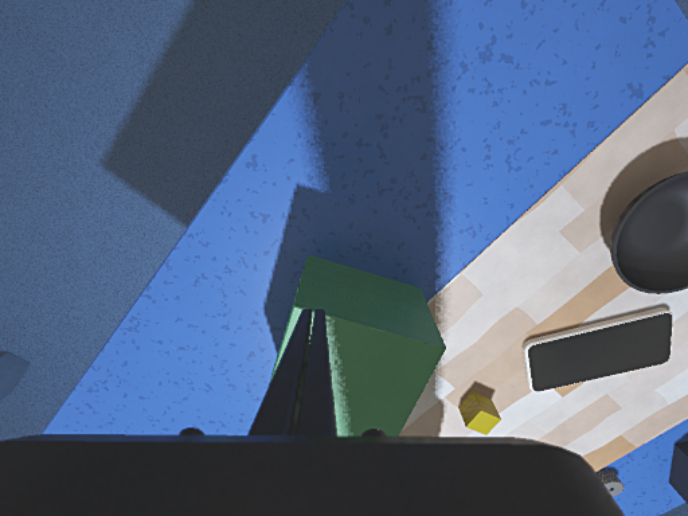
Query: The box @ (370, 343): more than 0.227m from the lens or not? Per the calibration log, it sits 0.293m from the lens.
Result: Yes
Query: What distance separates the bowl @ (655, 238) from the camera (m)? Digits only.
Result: 0.369
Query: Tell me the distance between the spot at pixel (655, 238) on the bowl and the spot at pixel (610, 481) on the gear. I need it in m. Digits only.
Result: 0.394
